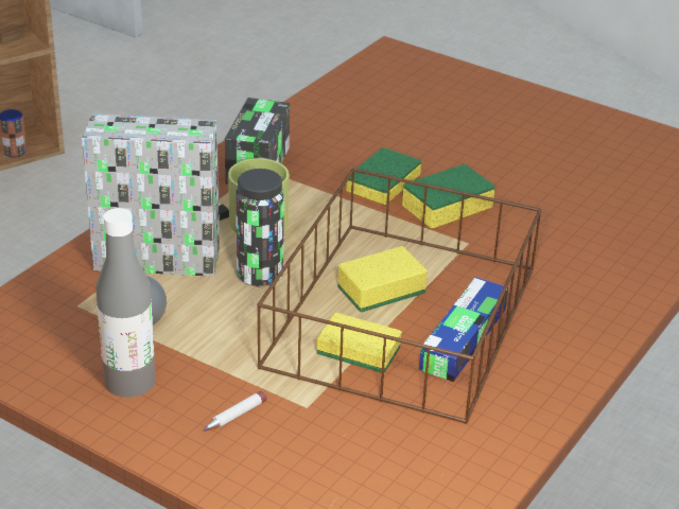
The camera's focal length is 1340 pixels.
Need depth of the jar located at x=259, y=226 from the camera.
1.67 metres

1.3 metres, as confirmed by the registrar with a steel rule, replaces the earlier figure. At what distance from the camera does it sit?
1.3 metres

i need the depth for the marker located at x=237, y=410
1.18 metres

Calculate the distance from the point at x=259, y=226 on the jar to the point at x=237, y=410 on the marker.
0.2 metres

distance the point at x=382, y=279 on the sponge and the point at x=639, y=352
0.26 metres

